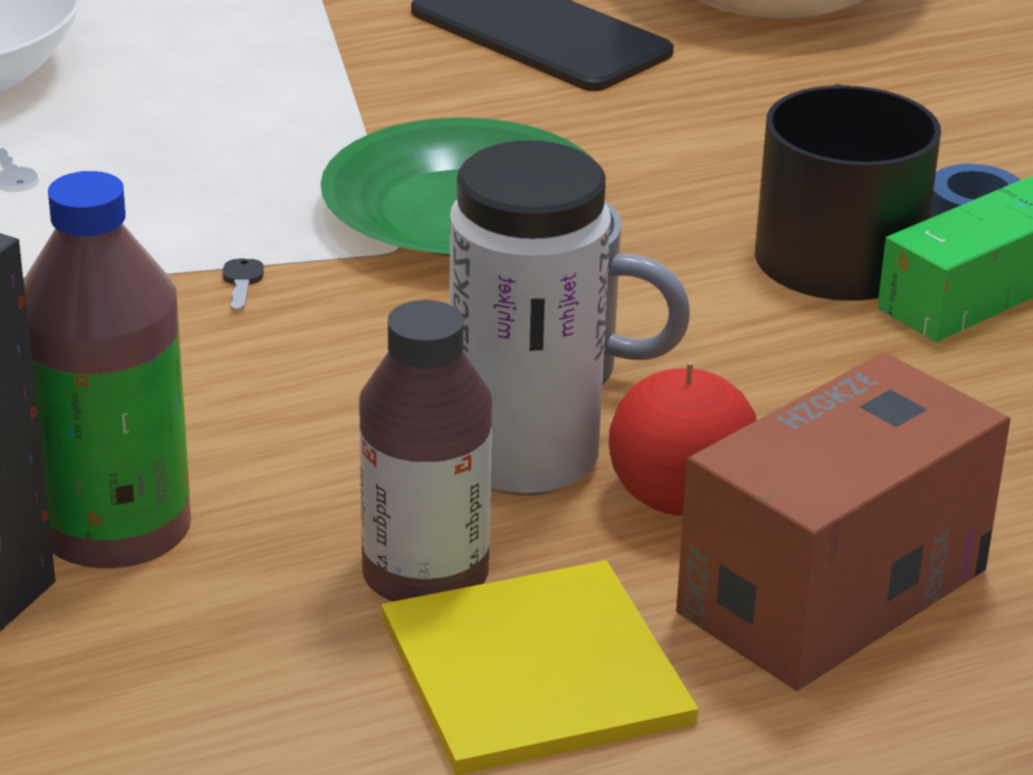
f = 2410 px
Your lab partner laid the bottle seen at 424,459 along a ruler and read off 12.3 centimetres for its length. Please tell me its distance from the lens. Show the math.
True size = 12.3 cm (as stated)
Edge pixels: (425, 300), (425, 595)
Apparent size = 595 - 300 = 295 px
Distance = focal length · true size / apparent size = 2410 · 12.3 / 295 = 100.5 cm
